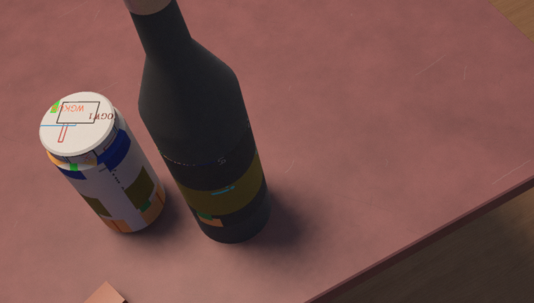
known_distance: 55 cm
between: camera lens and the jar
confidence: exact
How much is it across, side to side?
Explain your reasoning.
Distance = 55.0 cm (as stated)
Edge pixels: (74, 187), (134, 137)
Size in the image = sqrt((134 - 74)^2 + (187 - 137)^2) = 78 px
Focal length ≈ 600 px
Actual size = distance * size in the image / focal length = 55.0 * 78 / 600 = 7.2 cm
